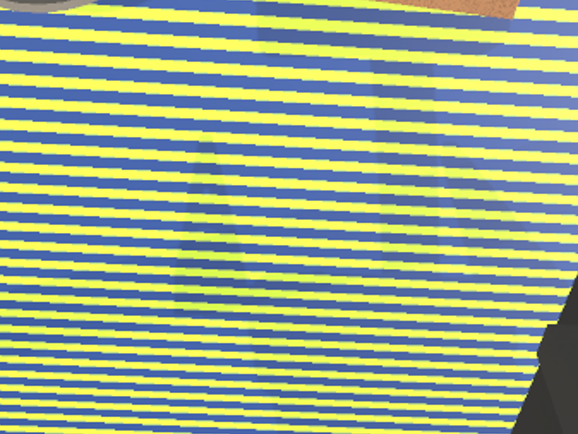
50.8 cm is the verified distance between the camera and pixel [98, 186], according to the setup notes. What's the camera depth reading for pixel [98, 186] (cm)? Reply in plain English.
That's given as 50.8 cm.

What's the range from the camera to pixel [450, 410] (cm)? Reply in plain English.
The camera is 65.5 cm from pixel [450, 410].

